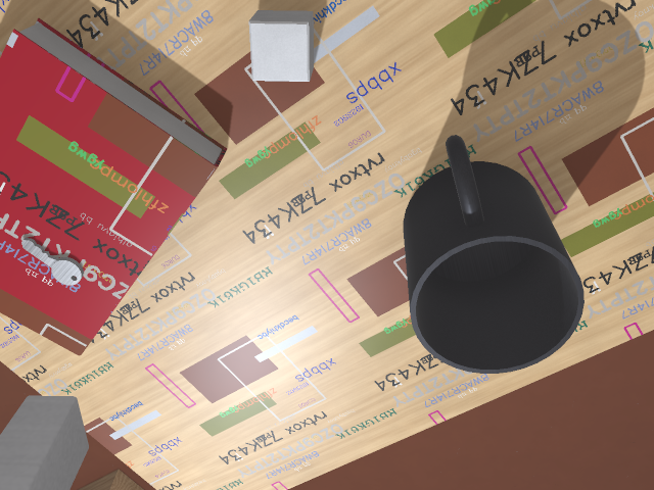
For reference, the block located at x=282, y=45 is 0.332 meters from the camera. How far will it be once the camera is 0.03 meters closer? 0.302 meters.
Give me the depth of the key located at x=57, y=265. Approx. 0.411 meters.
